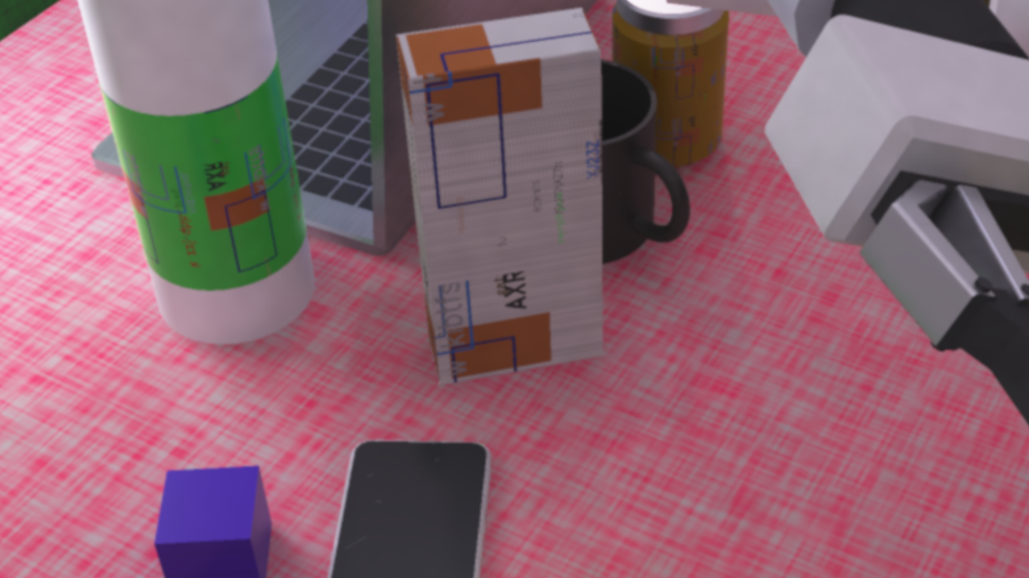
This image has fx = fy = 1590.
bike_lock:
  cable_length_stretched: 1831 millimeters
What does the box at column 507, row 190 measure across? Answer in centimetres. About 9.1 centimeters.
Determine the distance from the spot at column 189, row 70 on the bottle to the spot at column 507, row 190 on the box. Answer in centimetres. About 16 centimeters.
